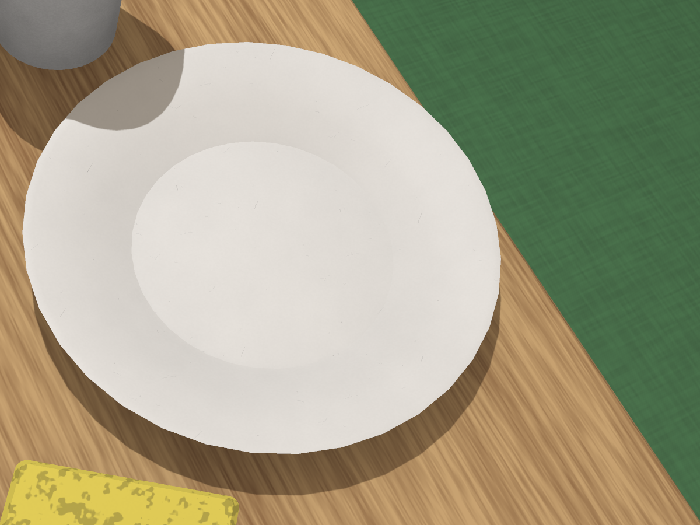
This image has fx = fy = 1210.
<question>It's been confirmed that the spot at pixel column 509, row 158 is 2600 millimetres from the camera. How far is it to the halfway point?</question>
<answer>1300 millimetres.</answer>
